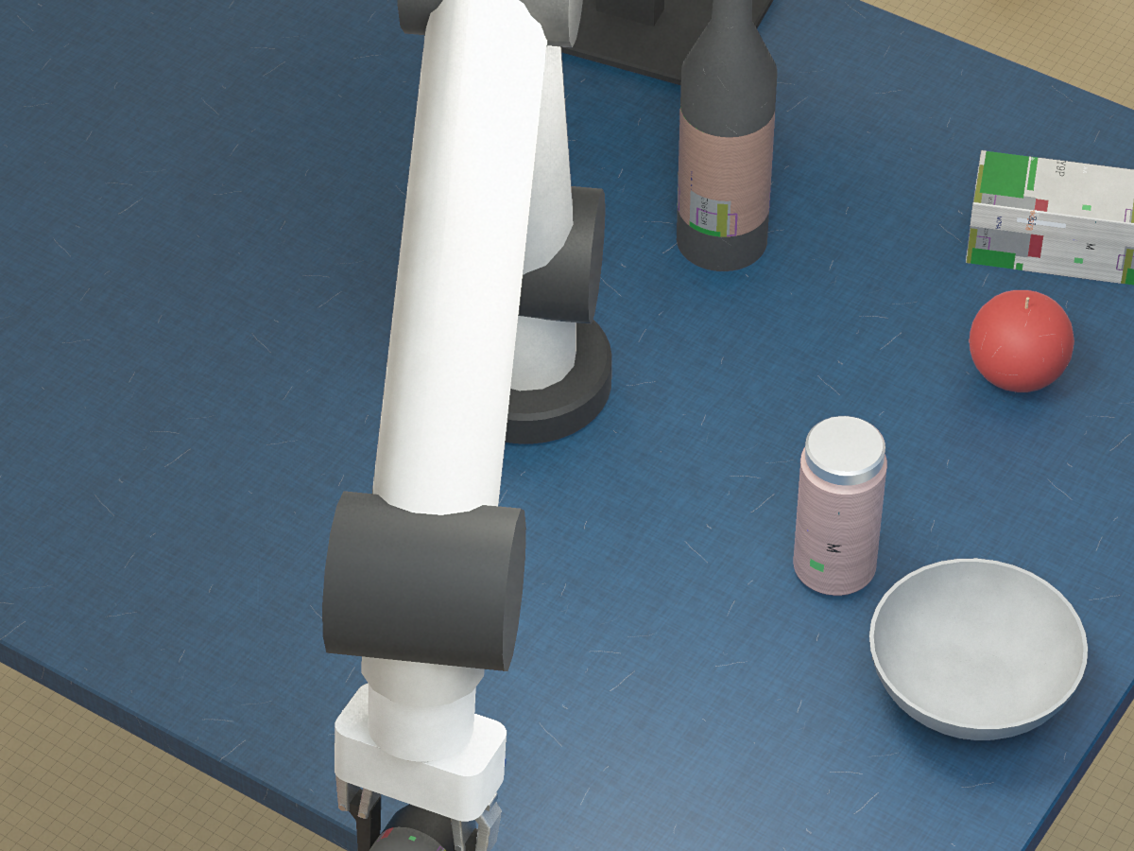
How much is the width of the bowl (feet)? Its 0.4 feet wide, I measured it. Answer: 0.4 feet wide.
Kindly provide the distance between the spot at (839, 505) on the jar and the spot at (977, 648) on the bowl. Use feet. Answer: It comes to 0.4 feet.
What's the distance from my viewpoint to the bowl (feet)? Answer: It's 6.2 feet away.
